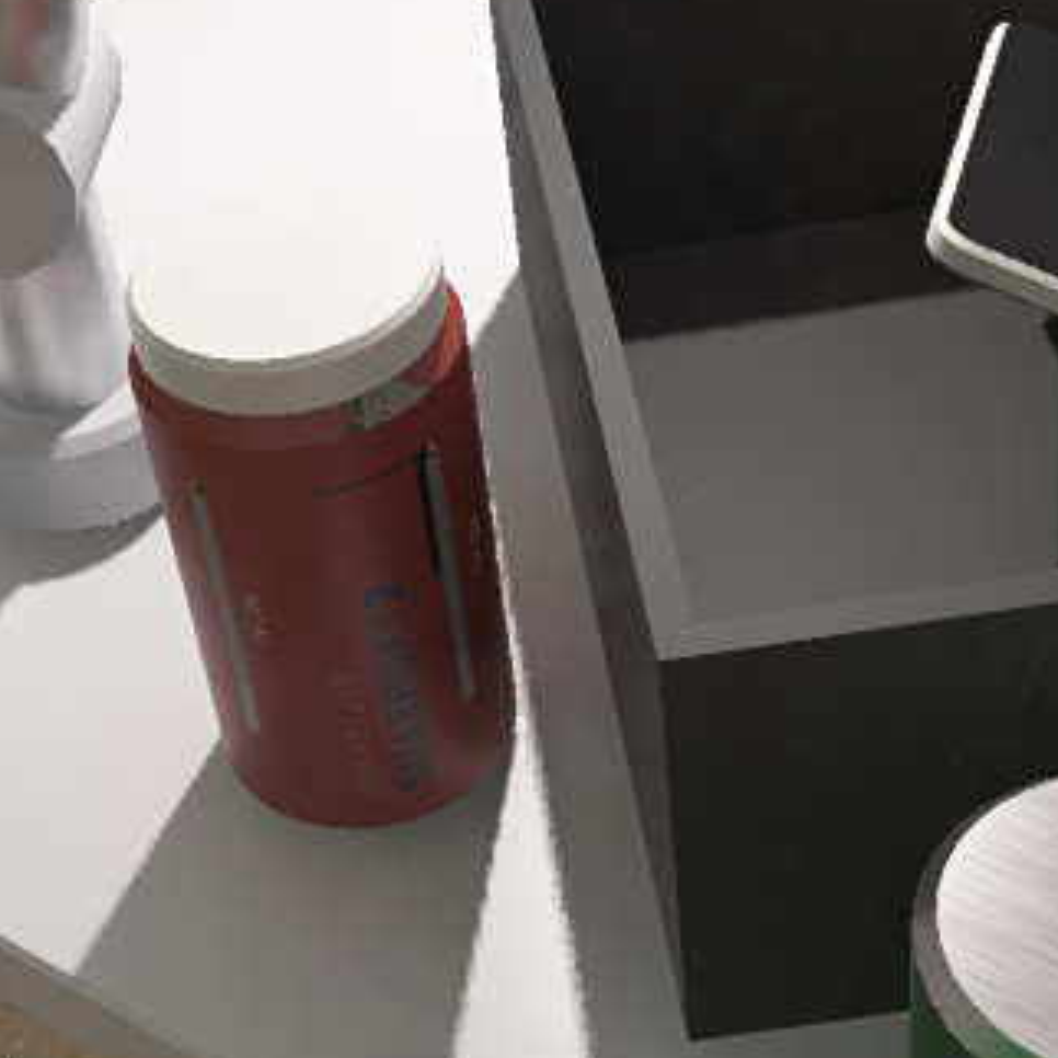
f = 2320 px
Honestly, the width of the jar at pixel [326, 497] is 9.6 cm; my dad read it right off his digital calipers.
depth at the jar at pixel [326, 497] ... 65.3 cm
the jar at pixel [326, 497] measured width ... 9.6 cm
